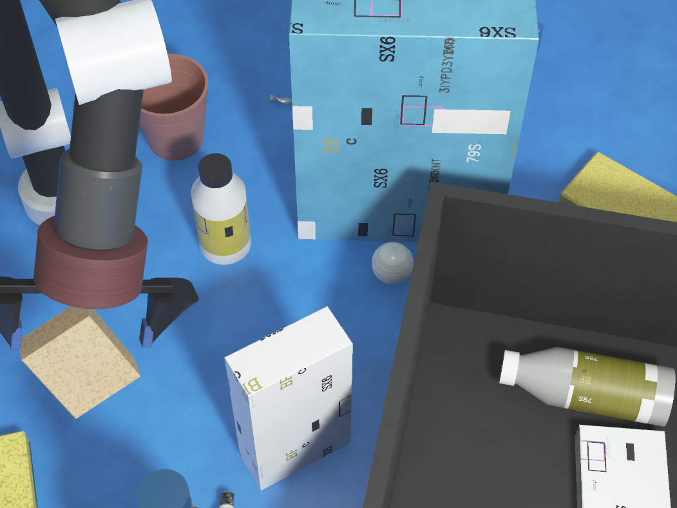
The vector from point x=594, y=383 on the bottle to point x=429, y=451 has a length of 15.3cm.
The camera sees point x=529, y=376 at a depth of 102.7cm.
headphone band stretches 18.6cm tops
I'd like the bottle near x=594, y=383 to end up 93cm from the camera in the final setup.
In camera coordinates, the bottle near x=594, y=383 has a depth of 101.2cm.
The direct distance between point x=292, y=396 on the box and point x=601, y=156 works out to 46cm.
